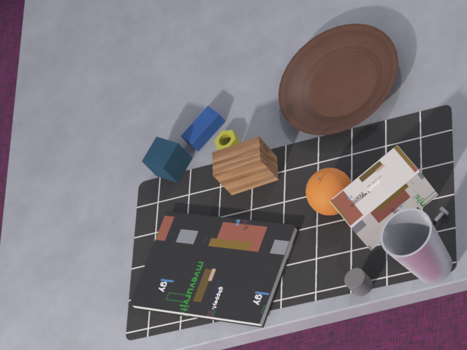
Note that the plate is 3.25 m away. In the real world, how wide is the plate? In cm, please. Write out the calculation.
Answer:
Depth = 325.0 cm (as stated)
Endpoints: (291, 125), (384, 33)
Span in pixels = sqrt((384 - 291)^2 + (125 - 33)^2) = 131 px
Focal length ≈ 1700 px
True span = depth * span in pixels / focal length = 325.0 * 131 / 1700 = 25.0 cm
